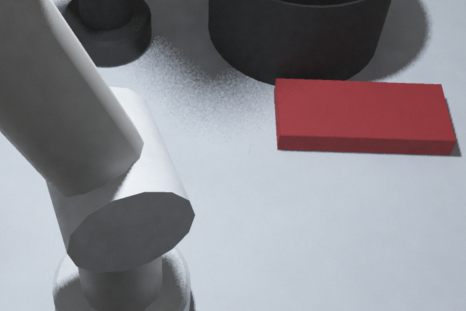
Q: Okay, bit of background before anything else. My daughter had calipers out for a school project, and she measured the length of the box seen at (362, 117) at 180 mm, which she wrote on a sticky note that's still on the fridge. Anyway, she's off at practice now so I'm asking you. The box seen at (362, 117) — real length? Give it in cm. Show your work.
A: True size = 18.0 cm (from the question)
There's nothing to calculate: the length is 18.0 cm.
